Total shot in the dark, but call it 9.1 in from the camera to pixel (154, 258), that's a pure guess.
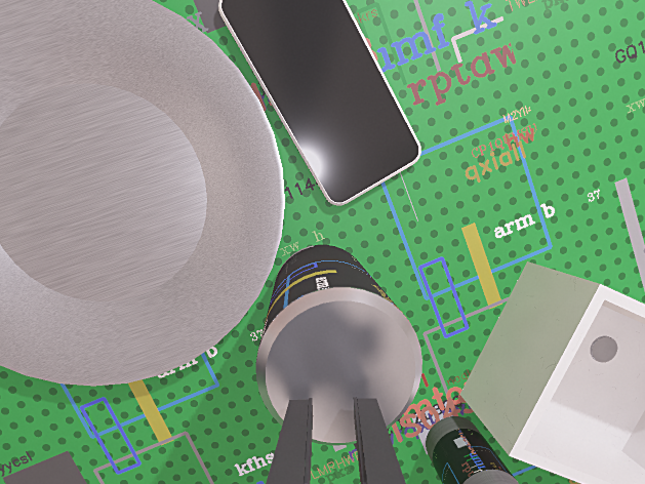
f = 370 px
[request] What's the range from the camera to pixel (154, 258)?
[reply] 9.8 in
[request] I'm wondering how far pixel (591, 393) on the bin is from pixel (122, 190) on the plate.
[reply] 14.6 in
